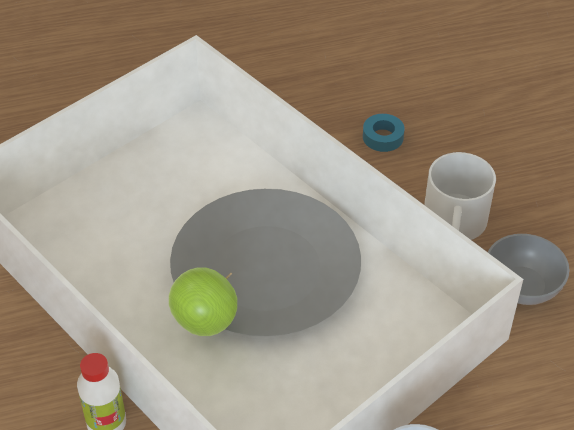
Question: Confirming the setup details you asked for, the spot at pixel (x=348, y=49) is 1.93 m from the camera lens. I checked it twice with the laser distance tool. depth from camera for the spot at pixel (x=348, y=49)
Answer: 1.93 m.

